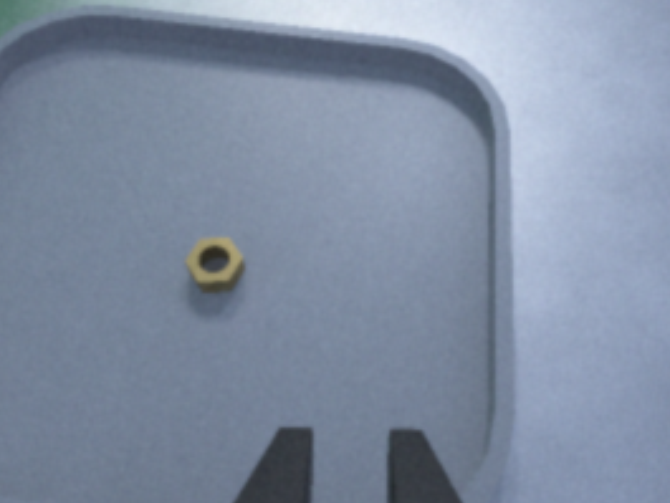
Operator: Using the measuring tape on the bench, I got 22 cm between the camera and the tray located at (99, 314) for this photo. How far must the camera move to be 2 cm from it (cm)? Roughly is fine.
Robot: 20 cm
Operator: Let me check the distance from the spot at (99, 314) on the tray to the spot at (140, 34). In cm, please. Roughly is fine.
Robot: approx. 13 cm
